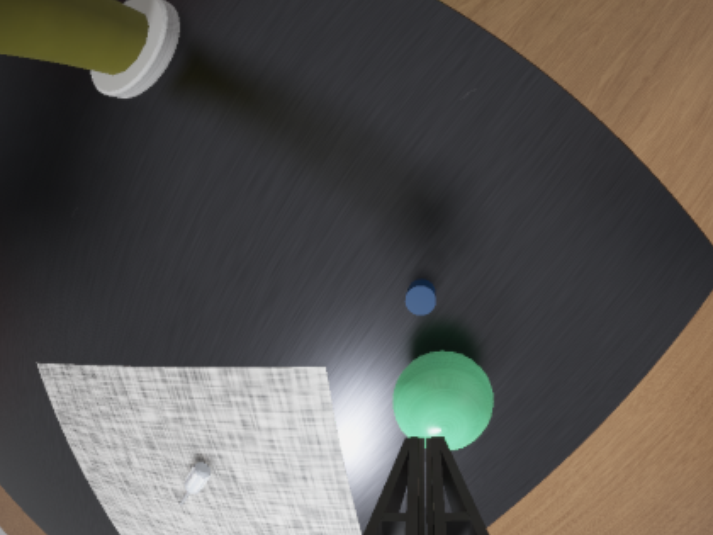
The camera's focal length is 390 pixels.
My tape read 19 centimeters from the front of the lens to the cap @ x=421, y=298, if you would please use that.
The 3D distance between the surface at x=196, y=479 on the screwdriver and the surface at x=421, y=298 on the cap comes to 22 centimeters.
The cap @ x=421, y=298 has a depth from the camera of 19 centimeters.
